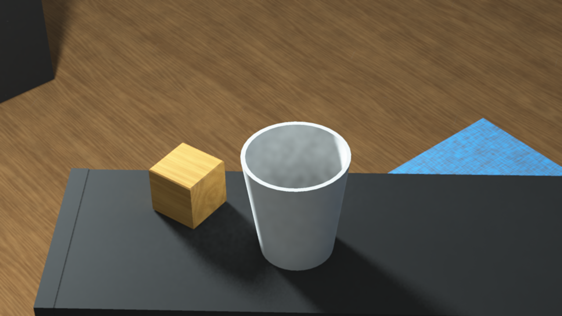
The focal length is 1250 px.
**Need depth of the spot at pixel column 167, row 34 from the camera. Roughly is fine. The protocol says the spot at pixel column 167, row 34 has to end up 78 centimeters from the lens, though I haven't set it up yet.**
~327 centimeters.

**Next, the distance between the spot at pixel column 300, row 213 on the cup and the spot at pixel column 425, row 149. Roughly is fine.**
~203 centimeters.

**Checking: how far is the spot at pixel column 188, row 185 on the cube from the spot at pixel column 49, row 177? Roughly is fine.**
~194 centimeters.

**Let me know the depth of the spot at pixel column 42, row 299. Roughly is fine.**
~90 centimeters.

